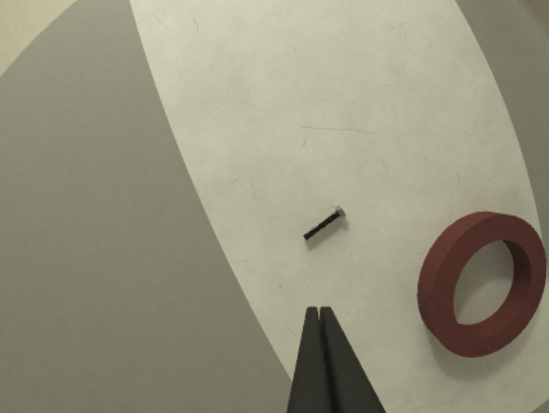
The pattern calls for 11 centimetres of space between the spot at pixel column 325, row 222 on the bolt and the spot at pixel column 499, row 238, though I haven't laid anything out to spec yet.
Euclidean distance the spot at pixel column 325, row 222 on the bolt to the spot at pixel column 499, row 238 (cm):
12.6
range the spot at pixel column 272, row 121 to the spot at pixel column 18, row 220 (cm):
24.2
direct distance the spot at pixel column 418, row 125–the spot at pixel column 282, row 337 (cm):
18
